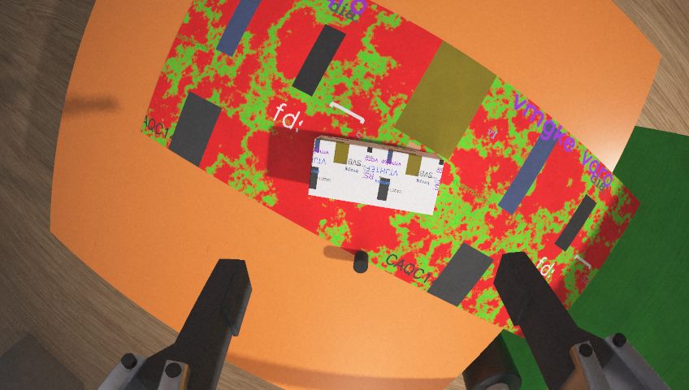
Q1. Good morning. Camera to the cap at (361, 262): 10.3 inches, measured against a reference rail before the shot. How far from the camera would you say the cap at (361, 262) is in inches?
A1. 10.3 inches.

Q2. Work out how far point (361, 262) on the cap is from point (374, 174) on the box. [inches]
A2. 3 inches.

